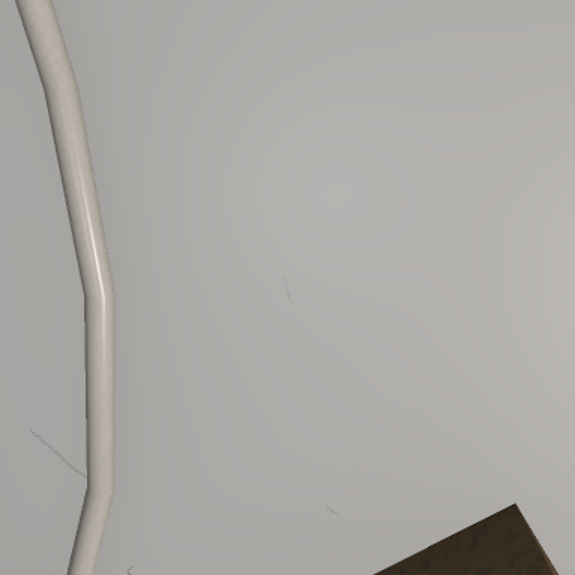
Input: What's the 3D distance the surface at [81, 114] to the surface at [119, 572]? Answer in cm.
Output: 10.2
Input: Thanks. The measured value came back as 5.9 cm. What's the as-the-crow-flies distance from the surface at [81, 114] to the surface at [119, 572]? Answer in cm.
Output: 5.9
